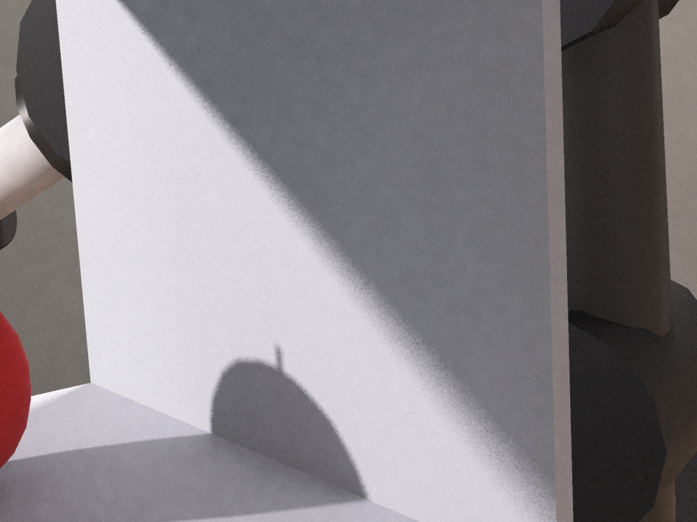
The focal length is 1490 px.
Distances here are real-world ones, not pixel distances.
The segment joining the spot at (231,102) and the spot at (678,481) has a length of 292.5 centimeters.
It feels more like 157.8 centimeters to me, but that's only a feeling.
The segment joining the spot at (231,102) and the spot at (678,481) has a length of 292.5 centimeters.
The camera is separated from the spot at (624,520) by 60.9 centimeters.
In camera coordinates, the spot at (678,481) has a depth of 326.1 centimeters.
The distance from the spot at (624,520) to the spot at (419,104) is 26.6 centimeters.
